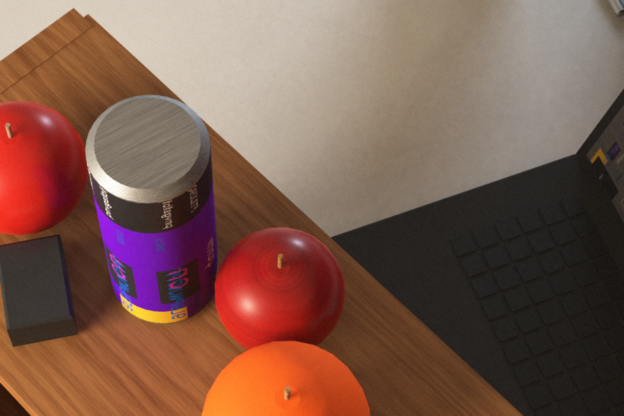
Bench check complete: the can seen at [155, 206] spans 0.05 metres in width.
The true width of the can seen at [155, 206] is 0.05 metres.
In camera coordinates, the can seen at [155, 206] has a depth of 0.618 metres.
